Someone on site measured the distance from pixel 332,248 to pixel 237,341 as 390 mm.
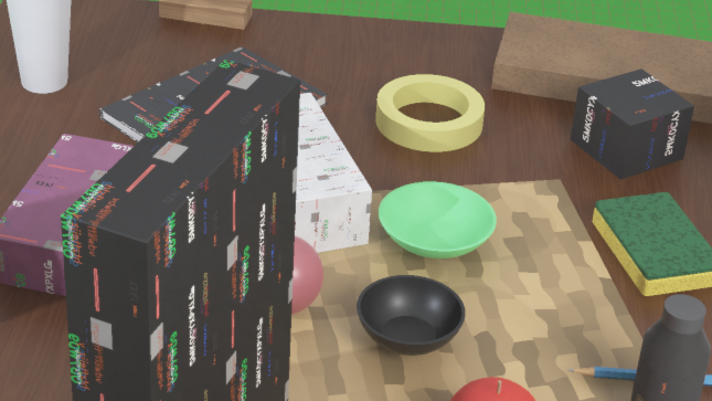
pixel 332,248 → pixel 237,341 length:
390 mm
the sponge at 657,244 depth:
1673 mm
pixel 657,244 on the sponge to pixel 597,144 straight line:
211 mm
